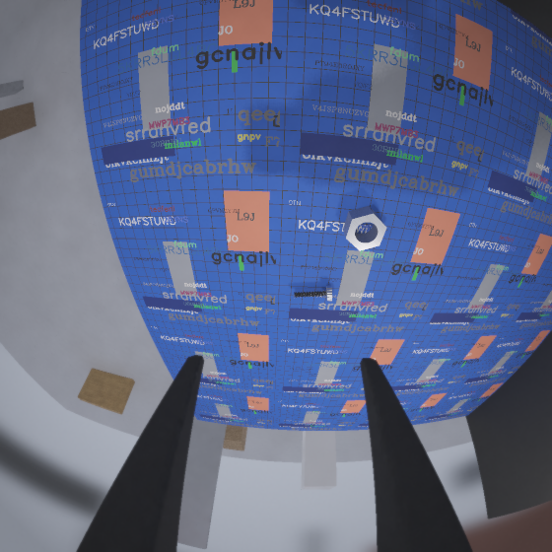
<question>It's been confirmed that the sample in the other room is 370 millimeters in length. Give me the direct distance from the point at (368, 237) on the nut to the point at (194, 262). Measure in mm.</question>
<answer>207 millimeters</answer>
